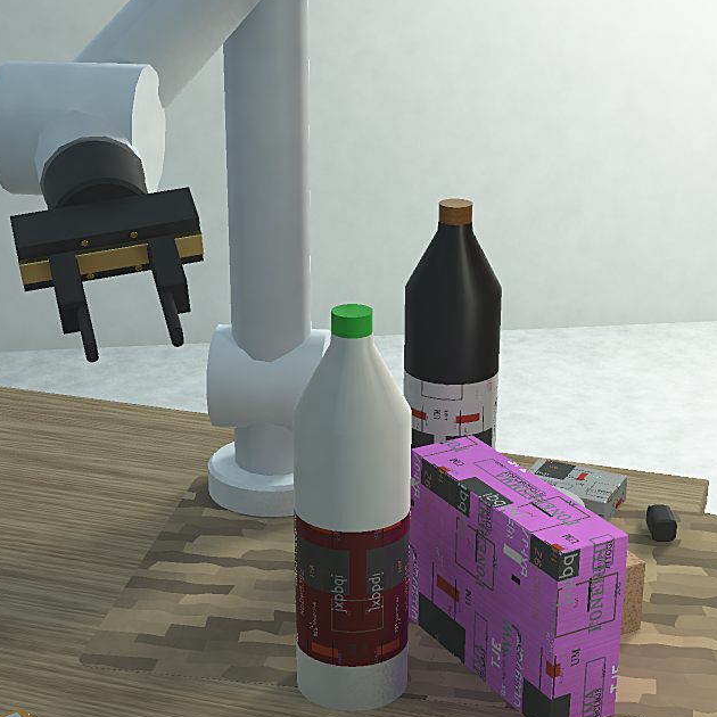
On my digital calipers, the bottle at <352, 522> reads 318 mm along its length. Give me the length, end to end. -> 318 mm
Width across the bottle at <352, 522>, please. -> ~85 mm
